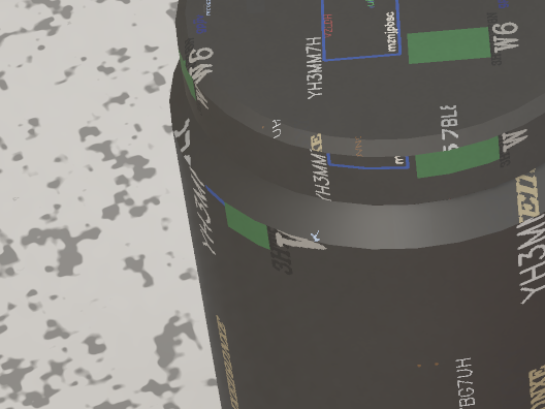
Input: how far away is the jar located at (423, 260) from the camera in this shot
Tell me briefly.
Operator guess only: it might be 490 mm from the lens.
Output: Measured from the camera, the jar located at (423, 260) is 491 mm away.
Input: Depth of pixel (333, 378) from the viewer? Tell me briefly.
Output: The distance between the lens and pixel (333, 378) is 516 mm.
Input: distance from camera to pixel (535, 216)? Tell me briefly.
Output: Pixel (535, 216) sits 492 mm from the camera.
